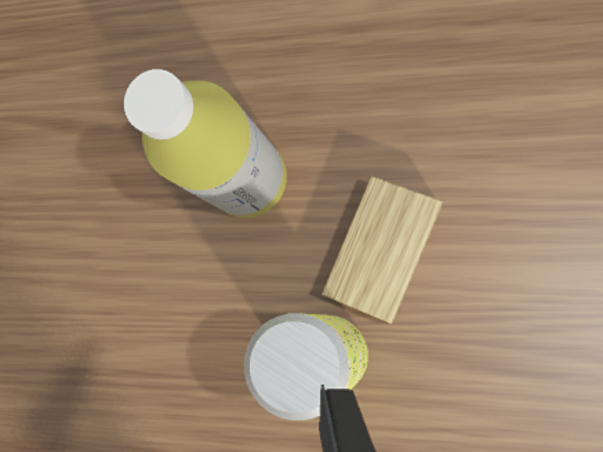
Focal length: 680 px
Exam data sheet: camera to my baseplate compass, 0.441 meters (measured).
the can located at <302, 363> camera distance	0.332 meters
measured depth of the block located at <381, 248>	0.441 meters
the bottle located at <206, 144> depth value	0.344 meters
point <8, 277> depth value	0.512 meters
